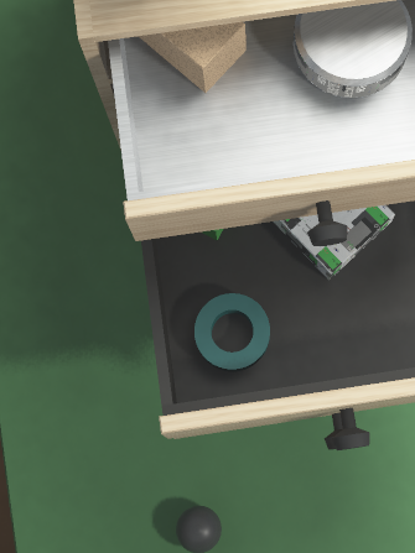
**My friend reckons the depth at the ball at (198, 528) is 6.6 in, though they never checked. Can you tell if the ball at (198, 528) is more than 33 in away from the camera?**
Yes.

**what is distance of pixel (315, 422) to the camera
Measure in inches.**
Looks like 48 in.

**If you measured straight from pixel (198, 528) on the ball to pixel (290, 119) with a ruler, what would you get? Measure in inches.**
It comes to 17.5 in.

